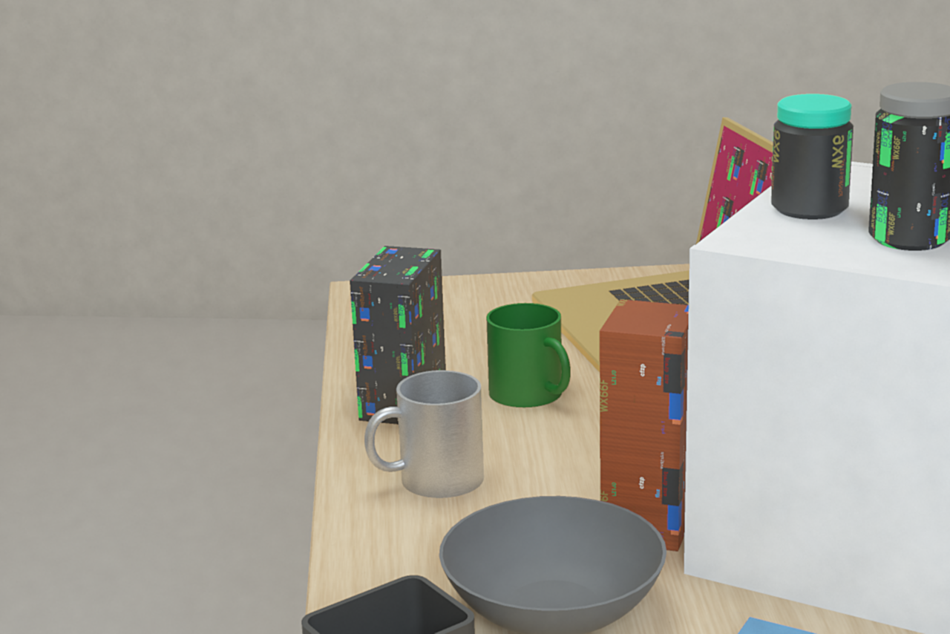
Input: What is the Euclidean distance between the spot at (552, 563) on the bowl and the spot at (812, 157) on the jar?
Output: 0.42 m or so.
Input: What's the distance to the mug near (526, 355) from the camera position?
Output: Approximately 1.72 m.
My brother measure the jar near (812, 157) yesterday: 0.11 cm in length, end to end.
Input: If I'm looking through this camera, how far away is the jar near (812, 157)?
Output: 1.33 m or so.
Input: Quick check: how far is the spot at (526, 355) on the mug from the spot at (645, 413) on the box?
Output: About 0.33 m, straight-line.
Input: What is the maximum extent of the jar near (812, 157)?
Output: 0.11 cm can't be right. It looks like about 0.11 m.
